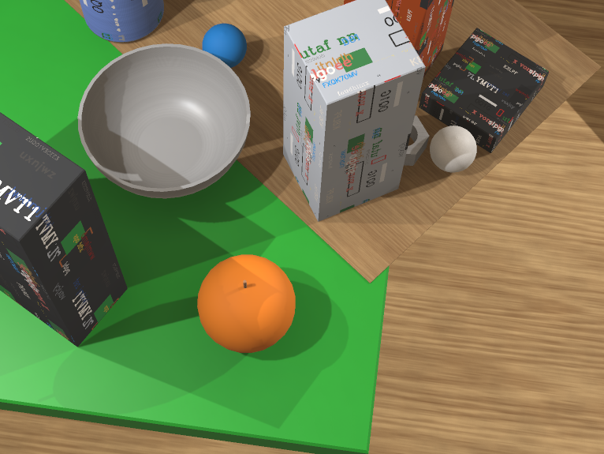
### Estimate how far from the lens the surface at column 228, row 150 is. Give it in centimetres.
88.2 cm.

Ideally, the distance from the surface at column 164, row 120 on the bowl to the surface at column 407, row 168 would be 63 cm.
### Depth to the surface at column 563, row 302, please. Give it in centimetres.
Estimated at 167.3 cm.

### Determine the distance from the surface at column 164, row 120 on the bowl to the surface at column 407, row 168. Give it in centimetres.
About 21.7 cm, straight-line.

